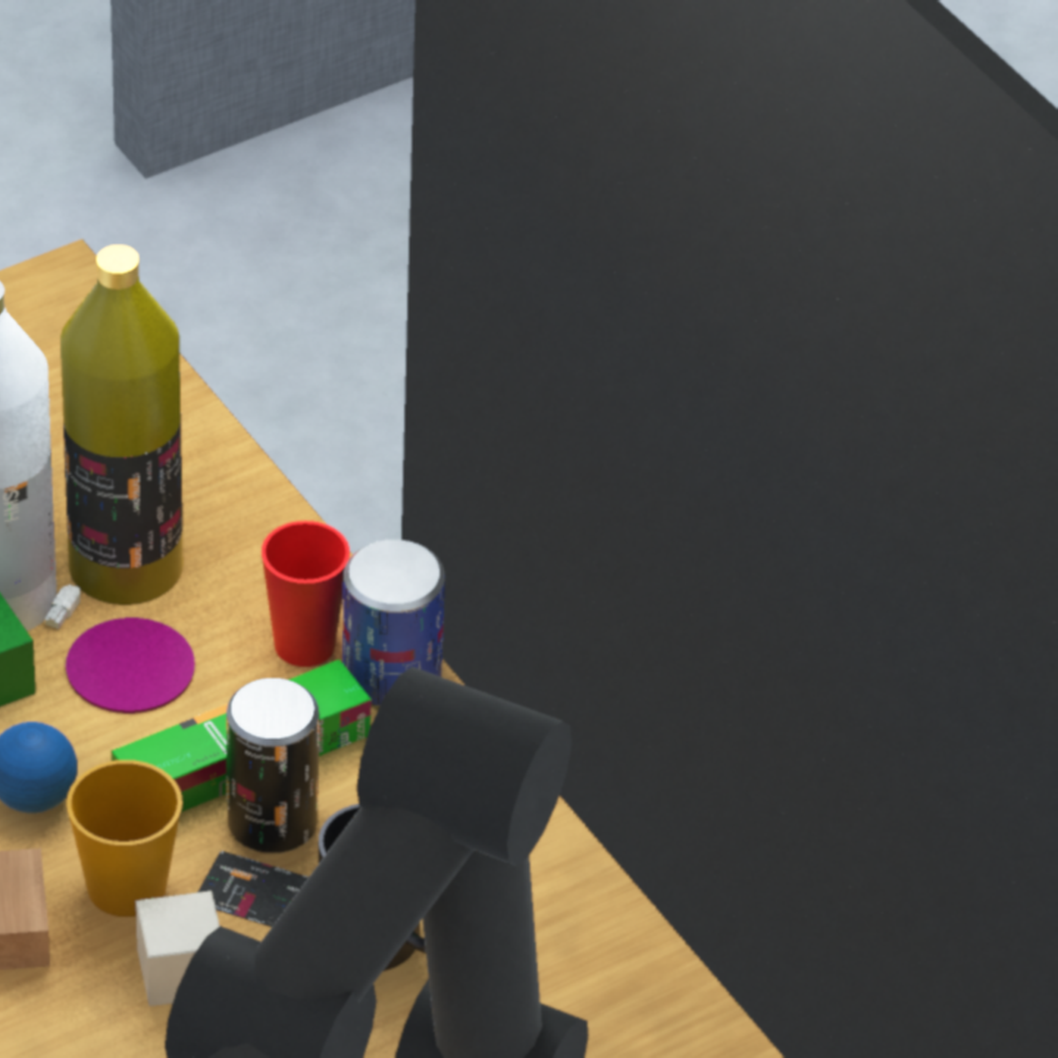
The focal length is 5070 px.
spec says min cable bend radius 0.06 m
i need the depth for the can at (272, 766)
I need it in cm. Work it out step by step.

Actual size ≈ 6.5 cm
Opposite edges: (227, 766), (318, 766)
Size in pixels = 318 - 227 = 91 px
Depth = focal length * actual size / size in pixels = 5070 * 6.5 / 91 = 362.1 cm
